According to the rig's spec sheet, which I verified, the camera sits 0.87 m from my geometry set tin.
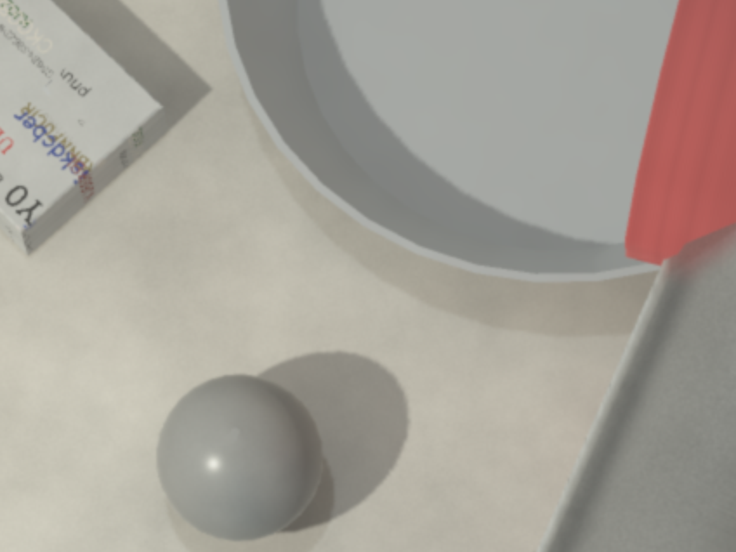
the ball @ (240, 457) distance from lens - 1.3 m
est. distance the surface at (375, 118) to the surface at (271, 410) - 0.14 m
